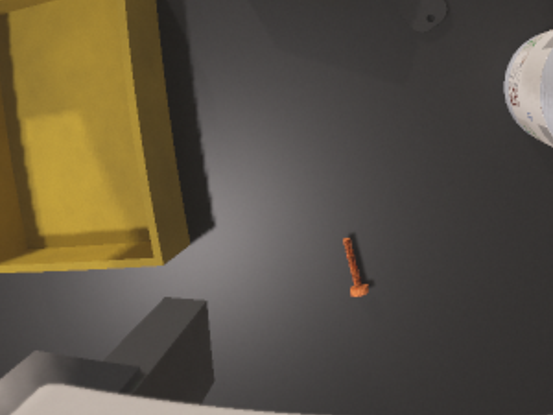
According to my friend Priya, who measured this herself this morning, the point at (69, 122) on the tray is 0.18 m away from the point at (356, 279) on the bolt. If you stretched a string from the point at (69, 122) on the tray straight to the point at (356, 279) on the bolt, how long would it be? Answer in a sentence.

Measured in 3D, the distance from the point at (69, 122) on the tray to the point at (356, 279) on the bolt is 0.18 m.

